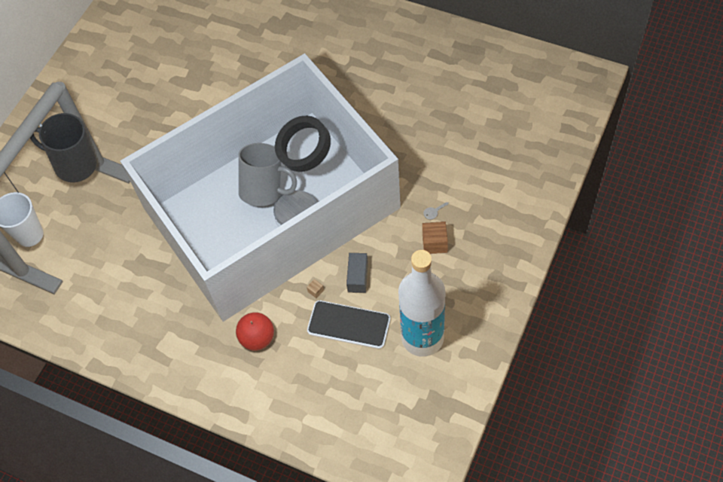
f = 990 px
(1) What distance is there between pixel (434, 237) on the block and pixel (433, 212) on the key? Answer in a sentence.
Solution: In the real scene, pixel (434, 237) on the block and pixel (433, 212) on the key are separated by 0.3 feet, point to point.
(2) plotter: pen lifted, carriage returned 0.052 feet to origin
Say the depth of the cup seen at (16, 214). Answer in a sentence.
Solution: The camera sees the cup seen at (16, 214) at a depth of 5.9 feet.
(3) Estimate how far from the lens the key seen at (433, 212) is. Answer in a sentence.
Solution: Relative to the camera, the key seen at (433, 212) sits at a depth of 6.2 feet.
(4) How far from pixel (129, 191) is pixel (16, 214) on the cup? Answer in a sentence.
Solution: Measured point to point, pixel (16, 214) on the cup and pixel (129, 191) are 0.8 feet apart.
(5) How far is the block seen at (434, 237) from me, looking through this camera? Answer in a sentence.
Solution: The block seen at (434, 237) sits 5.9 feet from the camera.
